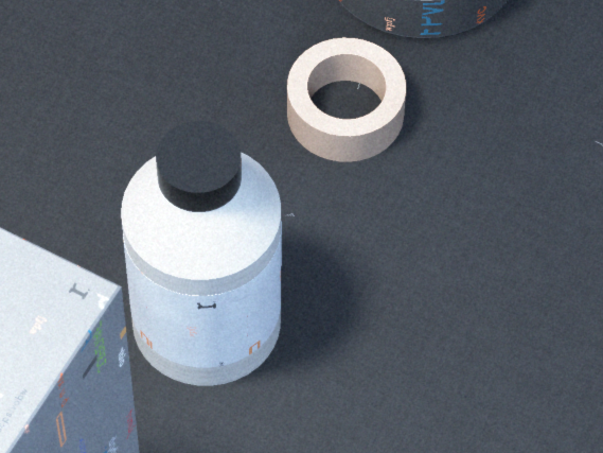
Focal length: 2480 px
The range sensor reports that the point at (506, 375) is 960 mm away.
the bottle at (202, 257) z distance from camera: 883 mm
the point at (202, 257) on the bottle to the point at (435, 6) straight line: 191 mm
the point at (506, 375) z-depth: 960 mm
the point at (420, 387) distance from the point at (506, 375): 34 mm
